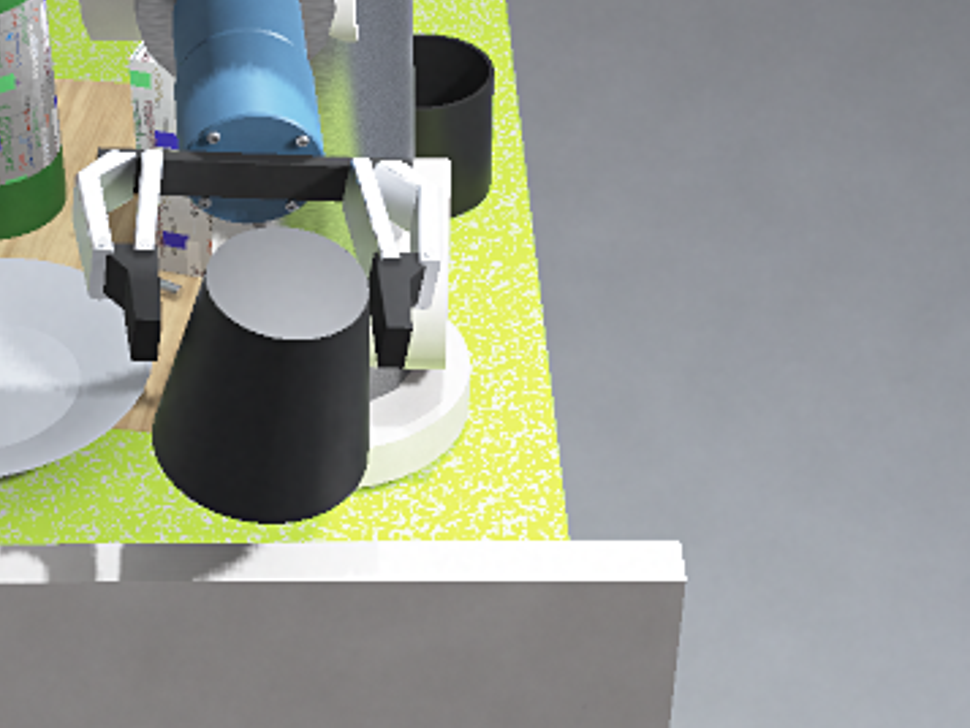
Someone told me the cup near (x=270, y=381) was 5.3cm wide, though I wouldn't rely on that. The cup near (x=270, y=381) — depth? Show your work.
Actual size ~ 6.9 cm
Edges: (169, 374), (368, 374)
Size in the image = 368 - 169 = 199 px
Focal length ~ 2240 px
Distance = focal length * actual size / size in the image = 2240 * 6.9 / 199 = 77.7 cm
